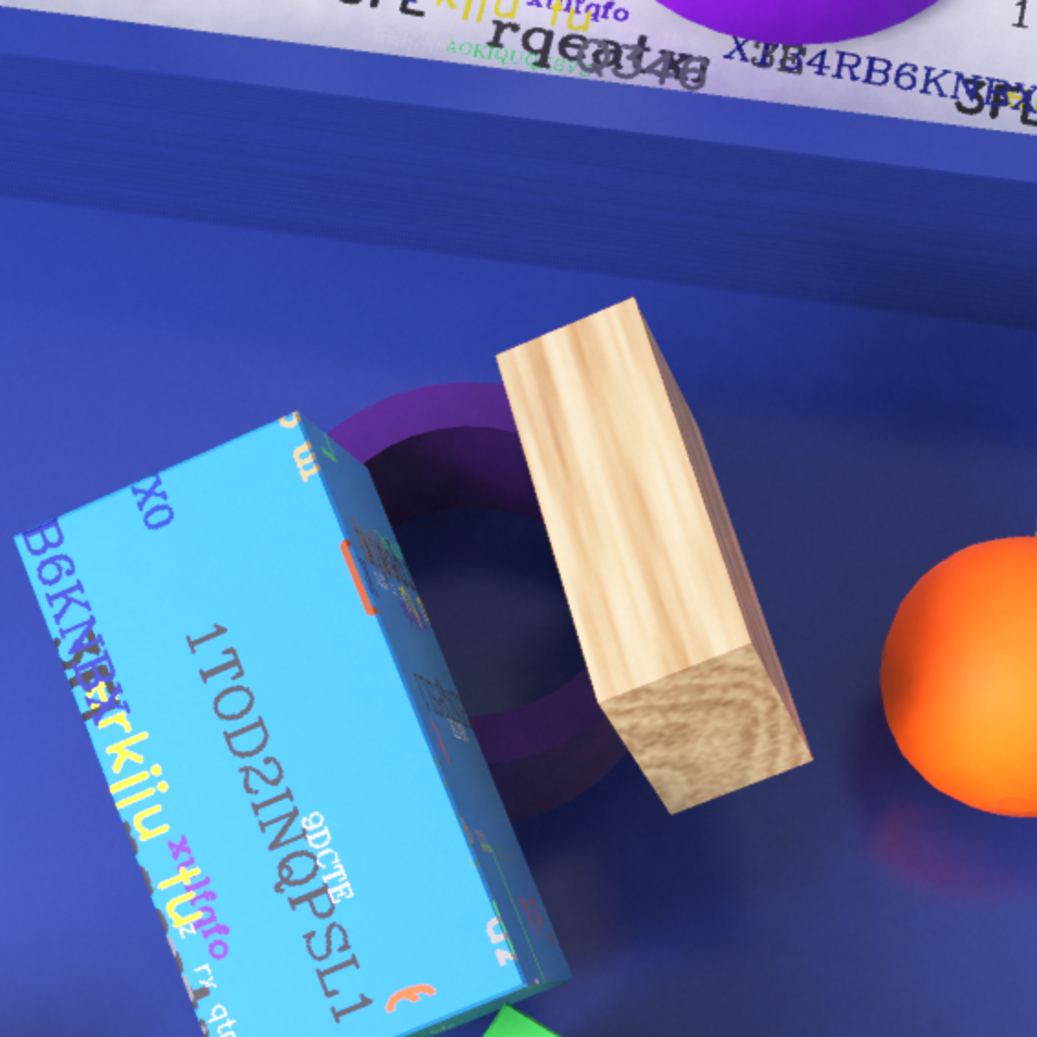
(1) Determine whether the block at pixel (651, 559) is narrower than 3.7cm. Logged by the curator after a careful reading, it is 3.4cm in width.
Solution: yes
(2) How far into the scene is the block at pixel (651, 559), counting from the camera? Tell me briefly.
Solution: Depth: 48.7cm.
